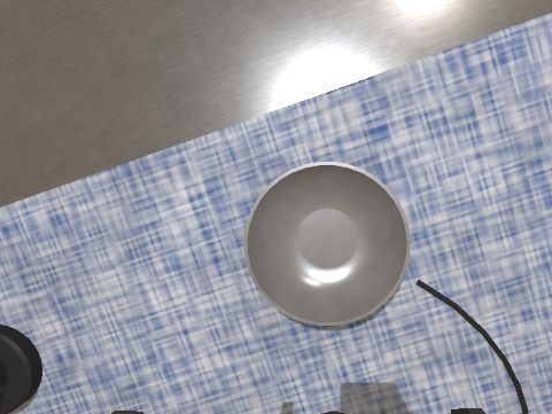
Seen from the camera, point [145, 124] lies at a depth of 115 centimetres.
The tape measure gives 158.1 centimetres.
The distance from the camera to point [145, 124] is 158.1 centimetres.
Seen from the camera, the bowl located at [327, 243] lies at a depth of 59.7 centimetres.
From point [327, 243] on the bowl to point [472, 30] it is 115.4 centimetres.
